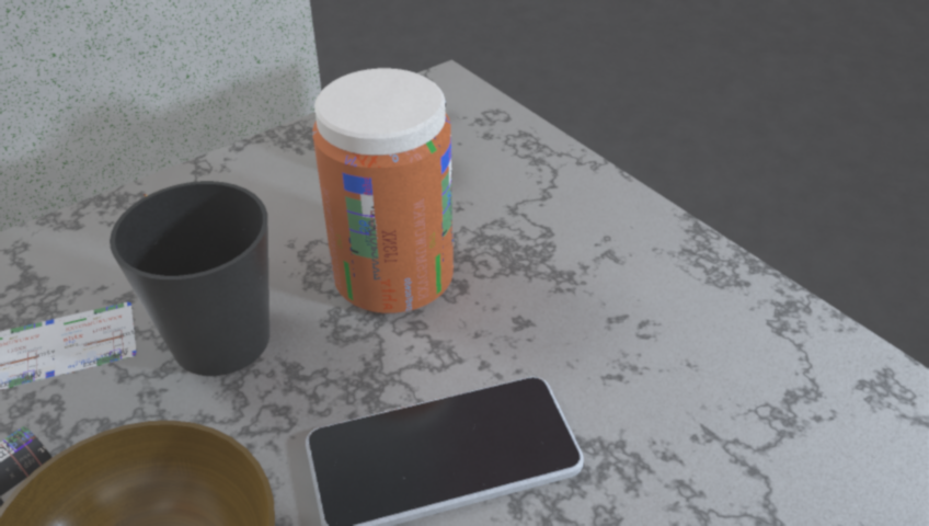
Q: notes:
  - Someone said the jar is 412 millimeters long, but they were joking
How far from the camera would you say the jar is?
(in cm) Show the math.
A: Real size ≈ 16.0 cm
Opposite edges: (380, 69), (385, 312)
Size in the image = √((385 − 380)² + (312 − 69)²) = 243 px
Focal length ≈ 860 px
Depth = focal length × real size ÷ size in the image = 860 × 16.0 ÷ 243 = 56.6 cm
